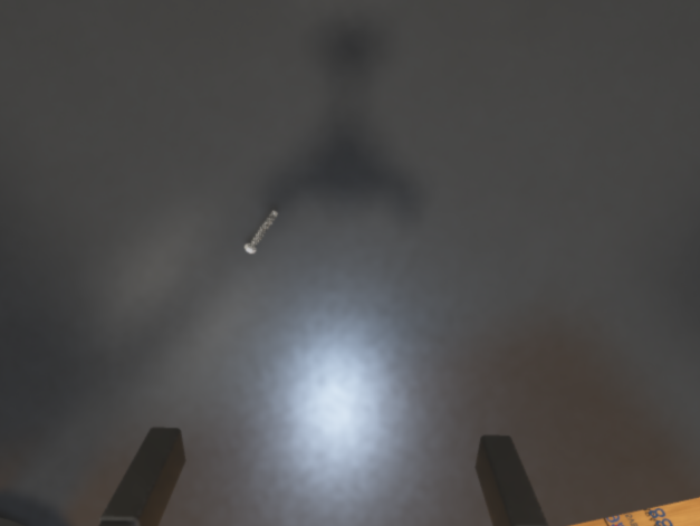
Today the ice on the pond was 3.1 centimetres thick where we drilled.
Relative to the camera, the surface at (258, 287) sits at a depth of 23 centimetres.
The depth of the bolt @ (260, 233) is 21 centimetres.
